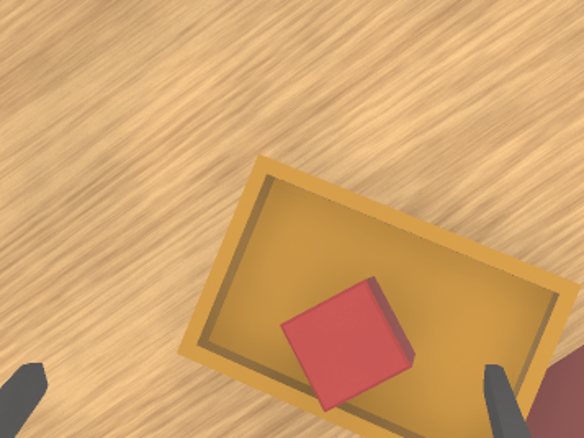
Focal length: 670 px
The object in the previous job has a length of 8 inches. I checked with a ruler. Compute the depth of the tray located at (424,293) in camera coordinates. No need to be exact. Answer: 11 inches
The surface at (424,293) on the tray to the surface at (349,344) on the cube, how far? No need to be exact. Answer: 2 inches
